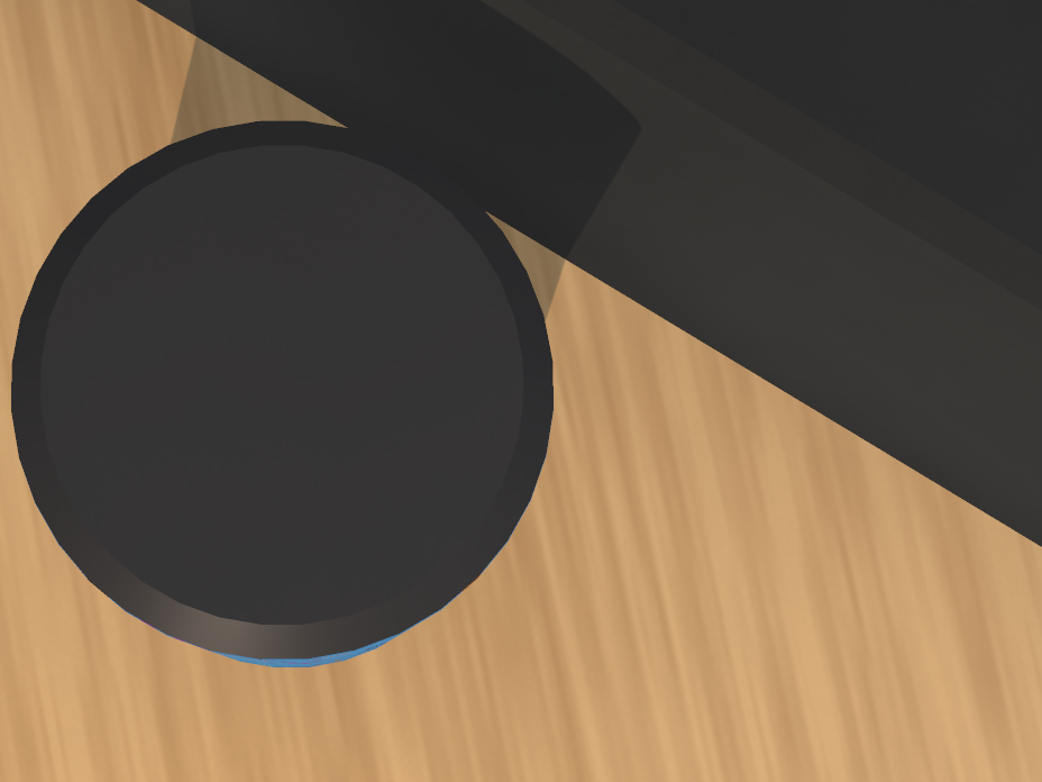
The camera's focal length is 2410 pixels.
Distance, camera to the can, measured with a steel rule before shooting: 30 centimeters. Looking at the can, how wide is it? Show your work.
Distance = 30.0 cm (from the question)
Edges: (27, 299), (536, 481)
Span in pixels = sqrt((536 - 27)^2 + (481 - 299)^2) = 541 px
Physical span = distance * span in pixels / focal length = 30.0 * 541 / 2410 = 6.7 cm
